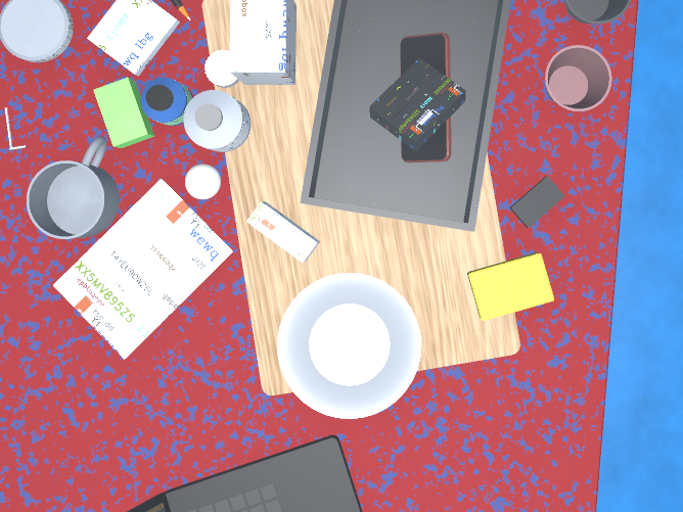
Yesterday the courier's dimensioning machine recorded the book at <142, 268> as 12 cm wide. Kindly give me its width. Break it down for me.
True size: about 12.0 cm (as stated)
No estimate is needed, so the answer is 12.0 cm.
